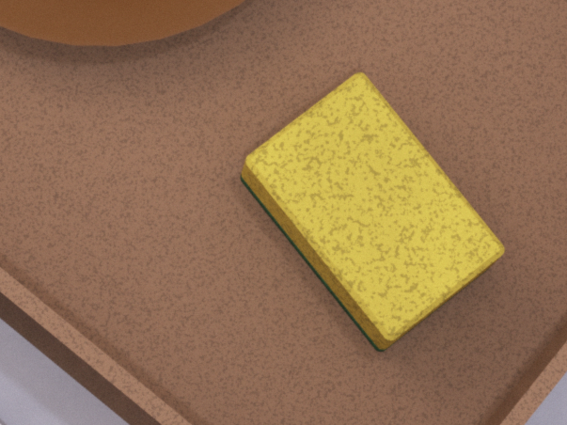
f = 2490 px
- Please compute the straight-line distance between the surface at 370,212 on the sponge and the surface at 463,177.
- 57 mm
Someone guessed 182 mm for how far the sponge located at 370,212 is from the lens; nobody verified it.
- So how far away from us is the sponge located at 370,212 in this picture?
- 939 mm
